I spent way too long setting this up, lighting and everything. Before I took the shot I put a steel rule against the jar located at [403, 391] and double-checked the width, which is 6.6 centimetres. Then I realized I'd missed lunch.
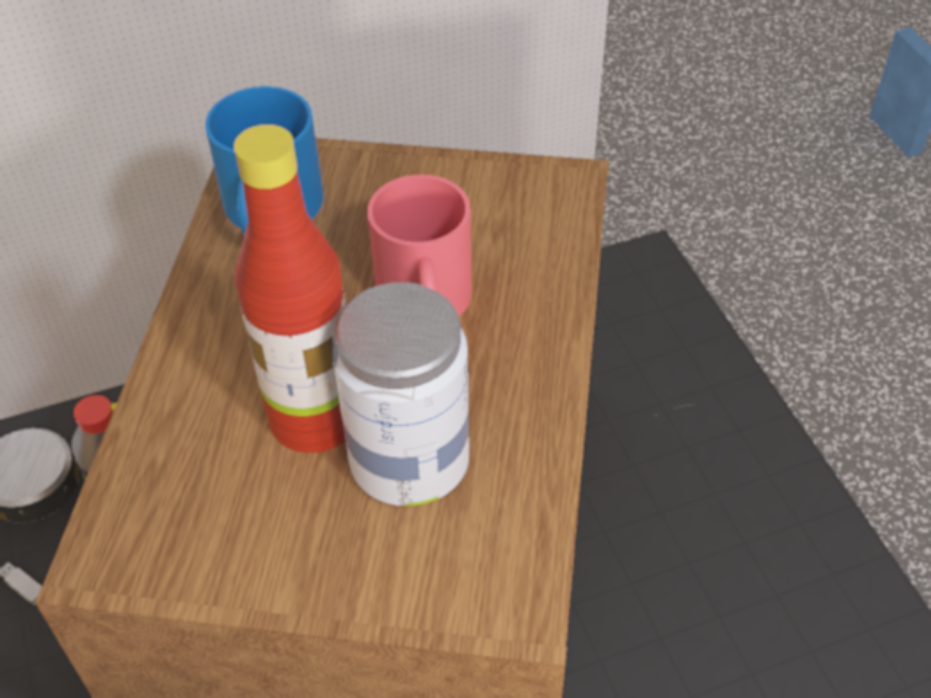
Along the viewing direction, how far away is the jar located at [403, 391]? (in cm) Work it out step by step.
Actual size ~ 6.6 cm, as given
Endpoints: (339, 396), (467, 391)
Size in pixels = sqrt((467 - 339)**2 + (396 - 391)**2) = 128 px
Focal length ~ 1190 px
Distance from the camera = focal length * actual size / size in pixels = 1190 * 6.6 / 128 = 61.4 cm
